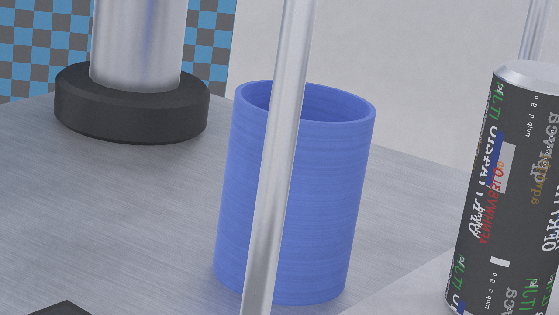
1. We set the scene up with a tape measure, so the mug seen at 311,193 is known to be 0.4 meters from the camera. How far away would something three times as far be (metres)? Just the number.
1.2
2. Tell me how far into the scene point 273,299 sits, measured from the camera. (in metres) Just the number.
0.416
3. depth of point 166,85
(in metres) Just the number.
0.594
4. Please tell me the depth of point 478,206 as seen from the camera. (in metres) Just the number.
0.383
